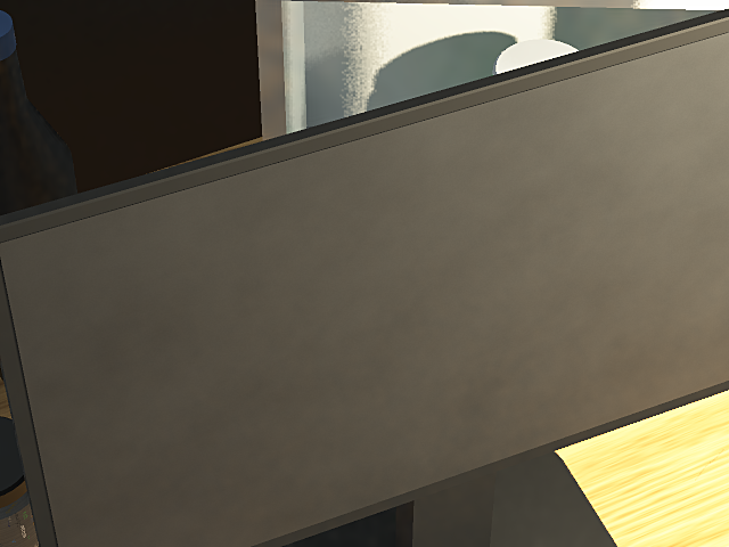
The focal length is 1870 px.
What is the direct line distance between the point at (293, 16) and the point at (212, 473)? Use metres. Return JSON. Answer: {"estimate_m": 0.394}
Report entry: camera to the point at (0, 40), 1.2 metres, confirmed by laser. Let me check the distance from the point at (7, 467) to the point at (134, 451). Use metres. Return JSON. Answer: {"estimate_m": 0.206}
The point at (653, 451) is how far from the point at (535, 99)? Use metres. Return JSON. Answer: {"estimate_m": 0.472}
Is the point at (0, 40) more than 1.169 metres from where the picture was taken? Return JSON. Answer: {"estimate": true}
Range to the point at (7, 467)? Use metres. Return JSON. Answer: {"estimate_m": 1.218}
